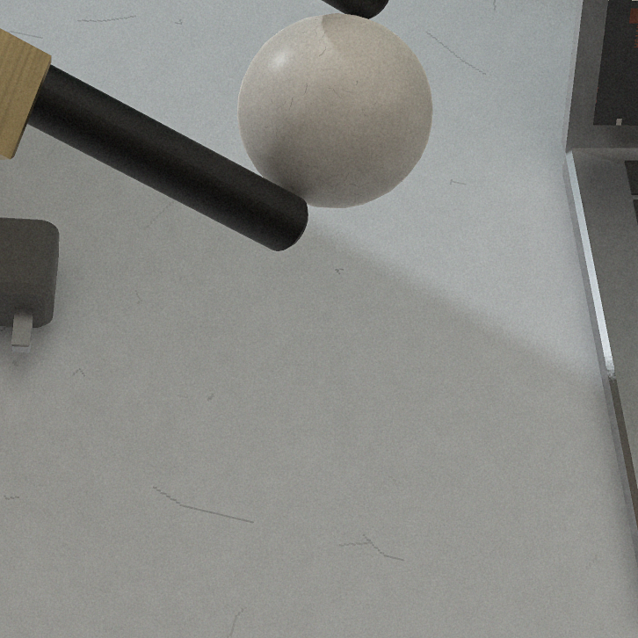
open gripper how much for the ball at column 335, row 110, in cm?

4.2 cm

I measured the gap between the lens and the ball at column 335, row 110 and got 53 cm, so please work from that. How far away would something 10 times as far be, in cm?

530 cm

